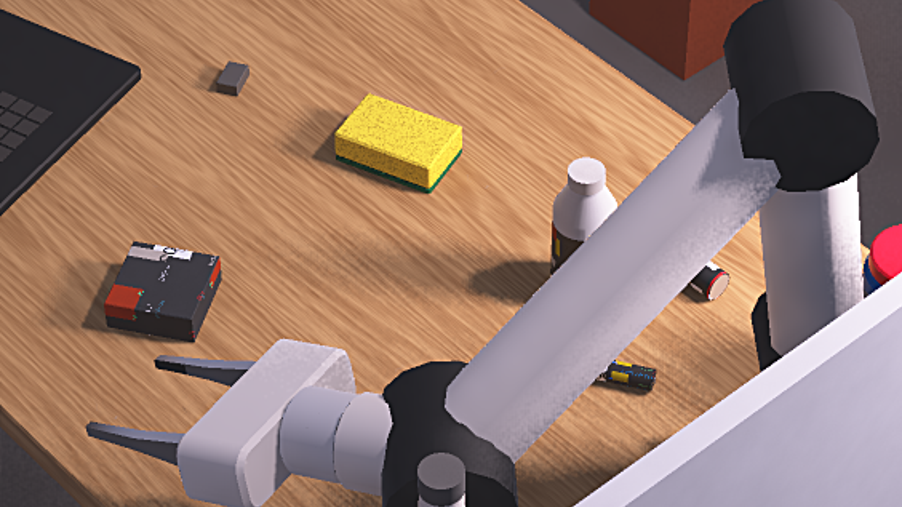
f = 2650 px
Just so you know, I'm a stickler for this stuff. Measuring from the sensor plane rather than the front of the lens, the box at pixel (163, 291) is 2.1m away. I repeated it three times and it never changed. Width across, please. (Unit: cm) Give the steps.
Depth ≈ 210.0 cm (your figure)
Opposite edges: (114, 282), (212, 300)
Size in pixels = √((212 − 114)² + (300 − 282)²) = 100 px
True size = depth × size in pixels ÷ focal length = 210.0 × 100 ÷ 2650 = 7.9 cm
